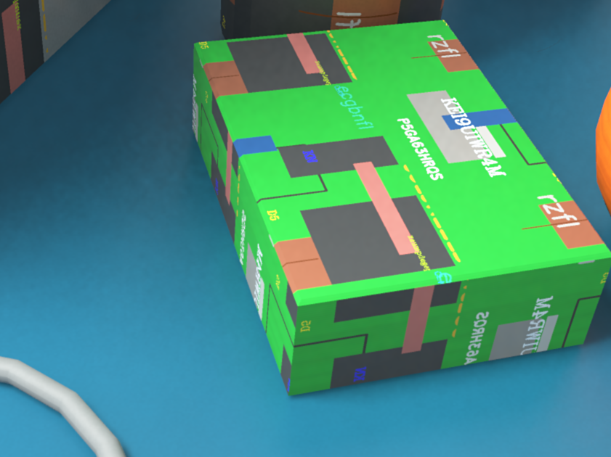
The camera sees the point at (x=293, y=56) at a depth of 27cm.
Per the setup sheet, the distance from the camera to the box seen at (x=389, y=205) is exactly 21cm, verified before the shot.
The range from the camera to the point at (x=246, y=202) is 22cm.
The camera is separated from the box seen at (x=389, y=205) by 21cm.
